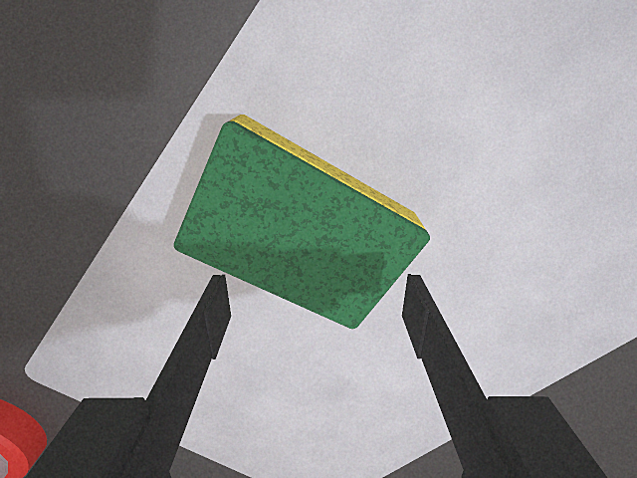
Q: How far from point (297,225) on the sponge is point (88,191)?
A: roughly 11.3 centimeters
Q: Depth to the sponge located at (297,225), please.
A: roughly 14.2 centimeters
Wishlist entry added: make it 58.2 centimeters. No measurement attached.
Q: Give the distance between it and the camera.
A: roughly 14.2 centimeters
